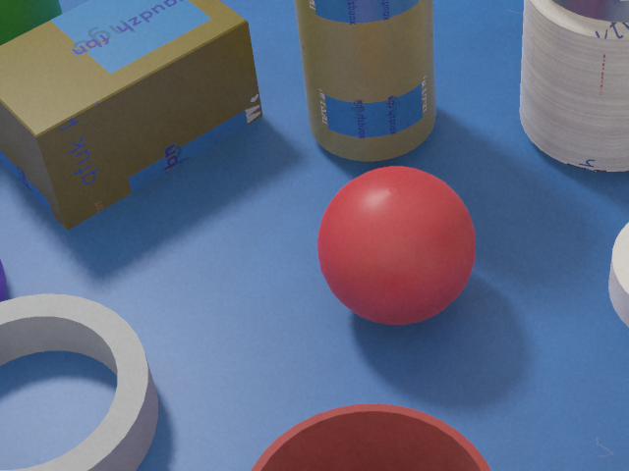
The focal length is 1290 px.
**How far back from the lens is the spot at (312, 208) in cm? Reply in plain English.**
Its depth is about 60.9 centimetres.

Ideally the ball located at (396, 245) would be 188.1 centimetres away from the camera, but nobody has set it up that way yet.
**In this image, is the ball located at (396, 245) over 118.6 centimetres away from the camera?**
No.

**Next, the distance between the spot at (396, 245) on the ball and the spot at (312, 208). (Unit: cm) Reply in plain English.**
I get 10.6 centimetres.

